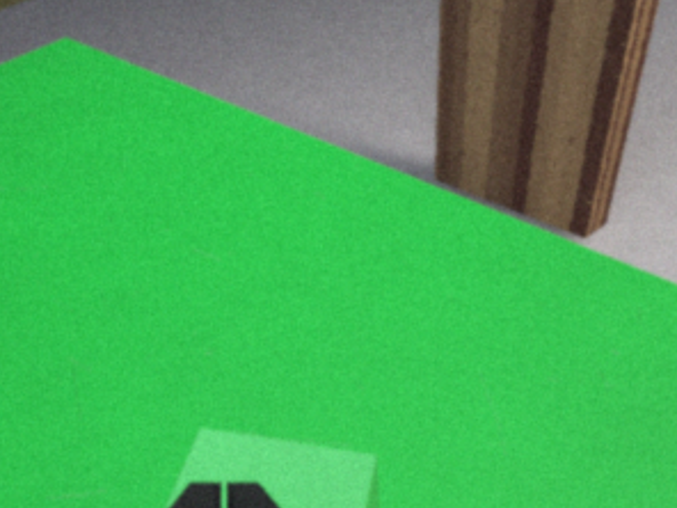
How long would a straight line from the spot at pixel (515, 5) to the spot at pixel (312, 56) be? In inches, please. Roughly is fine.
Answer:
52 in.
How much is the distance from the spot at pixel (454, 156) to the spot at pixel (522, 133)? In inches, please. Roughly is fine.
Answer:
8 in.
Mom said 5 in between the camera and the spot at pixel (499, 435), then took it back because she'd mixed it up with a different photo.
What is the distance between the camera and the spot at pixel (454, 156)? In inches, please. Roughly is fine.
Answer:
70 in.
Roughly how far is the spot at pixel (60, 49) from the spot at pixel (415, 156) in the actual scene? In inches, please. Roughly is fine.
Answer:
54 in.
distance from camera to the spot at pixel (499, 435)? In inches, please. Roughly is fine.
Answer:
10 in.
